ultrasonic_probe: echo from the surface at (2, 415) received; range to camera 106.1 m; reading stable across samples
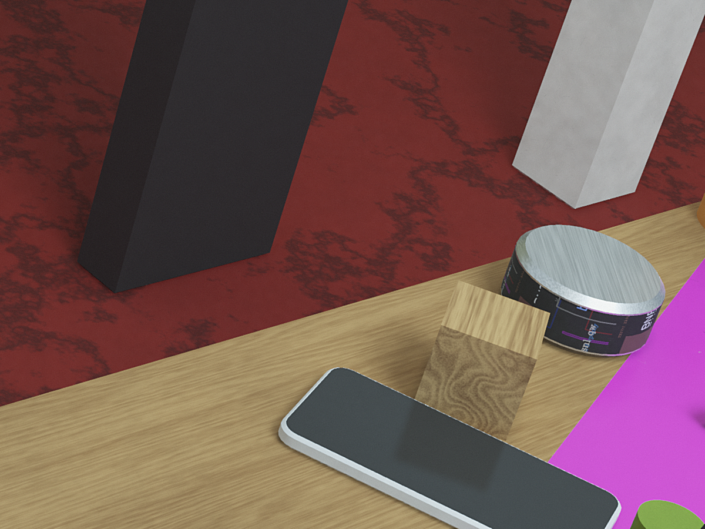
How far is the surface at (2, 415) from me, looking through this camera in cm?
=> About 106.1 cm, going by the photo. Is 106.1 m a typo?
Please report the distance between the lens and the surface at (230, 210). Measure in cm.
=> 258.7 cm
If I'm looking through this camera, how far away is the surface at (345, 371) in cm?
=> 116 cm
